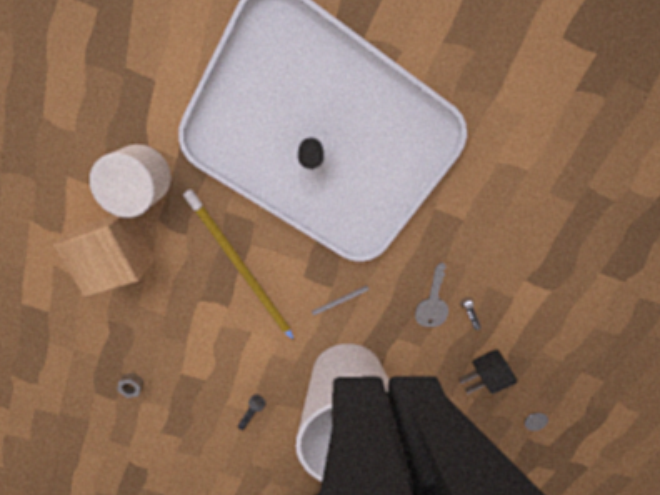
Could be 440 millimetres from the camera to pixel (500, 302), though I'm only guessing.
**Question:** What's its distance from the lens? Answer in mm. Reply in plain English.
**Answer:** Close to 366 millimetres.

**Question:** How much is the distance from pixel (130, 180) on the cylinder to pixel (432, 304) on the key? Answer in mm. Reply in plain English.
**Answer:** The distance is about 244 millimetres.

